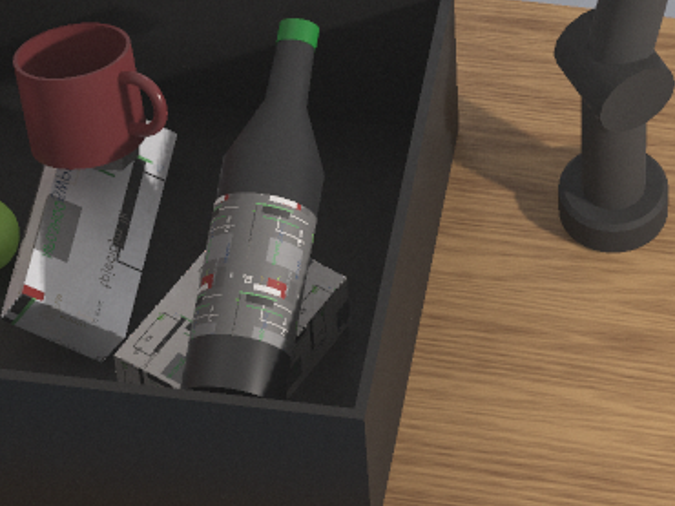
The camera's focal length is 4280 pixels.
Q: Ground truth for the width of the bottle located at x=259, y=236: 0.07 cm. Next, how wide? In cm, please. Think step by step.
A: 0.07 cm can't be right, so I'll go by the picture.
Distance from the camera: about 313.6 cm
Endpoints: (216, 199), (316, 217)
Apparent span = sqrt((316 - 216)^2 + (217 - 199)^2) = 102 px
Actual span = distance from the camera * apparent span / focal length = 313.6 * 102 / 4280 = 7.5 cm
